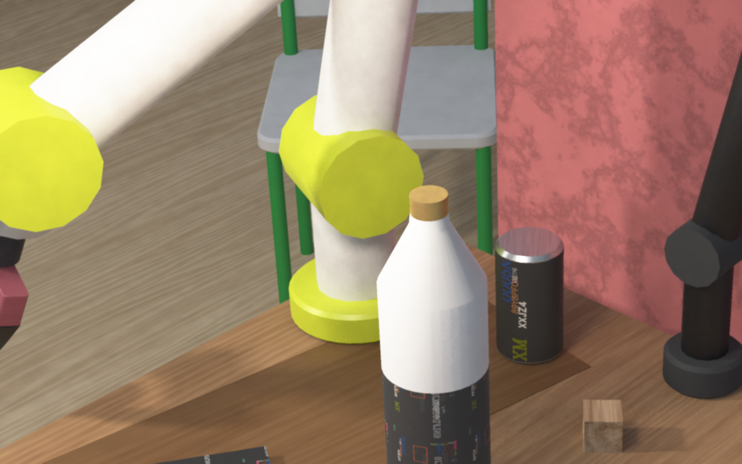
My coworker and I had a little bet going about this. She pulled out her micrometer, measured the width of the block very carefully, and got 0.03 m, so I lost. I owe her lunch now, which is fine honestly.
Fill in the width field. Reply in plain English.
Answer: Measured across, the block comes to 0.03 m.
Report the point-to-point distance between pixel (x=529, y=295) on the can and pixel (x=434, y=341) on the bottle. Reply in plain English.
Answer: Measured in 3D, the distance from pixel (x=529, y=295) on the can to pixel (x=434, y=341) on the bottle is 0.26 m.
